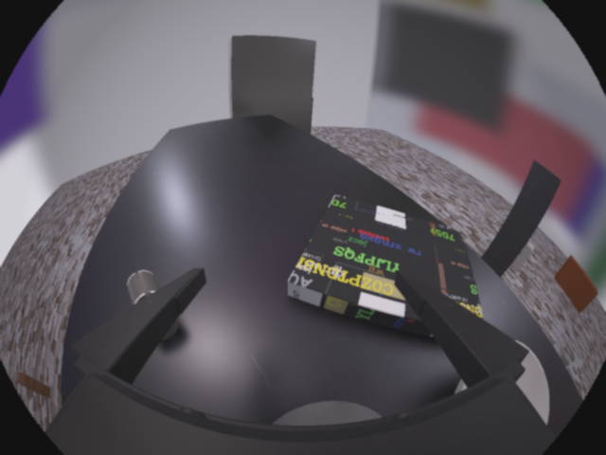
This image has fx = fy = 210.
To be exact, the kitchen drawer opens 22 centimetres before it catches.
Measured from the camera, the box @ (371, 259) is 19.3 centimetres away.
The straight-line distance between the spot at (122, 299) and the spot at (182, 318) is 8.5 centimetres.
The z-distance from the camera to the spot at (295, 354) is 13.9 centimetres.
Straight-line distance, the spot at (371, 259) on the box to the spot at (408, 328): 7.7 centimetres.
